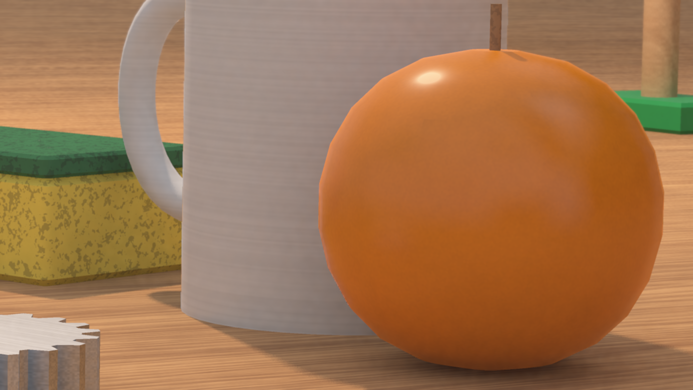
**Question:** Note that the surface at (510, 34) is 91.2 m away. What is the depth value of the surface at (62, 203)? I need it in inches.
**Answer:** approx. 27.6 inches

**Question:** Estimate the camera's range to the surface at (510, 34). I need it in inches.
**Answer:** Roughly 91.2 inches. The 91.2 m figure must have the wrong number or unit.

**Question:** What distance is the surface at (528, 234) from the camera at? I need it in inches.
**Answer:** approx. 21.6 inches

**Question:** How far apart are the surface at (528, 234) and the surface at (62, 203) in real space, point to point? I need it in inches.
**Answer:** approx. 7.4 inches

